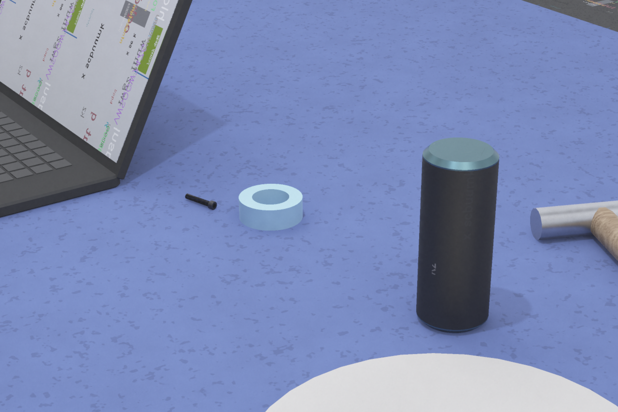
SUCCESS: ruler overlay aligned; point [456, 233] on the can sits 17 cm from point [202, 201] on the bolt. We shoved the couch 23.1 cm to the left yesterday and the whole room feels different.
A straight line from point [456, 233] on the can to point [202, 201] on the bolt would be 17 cm long.
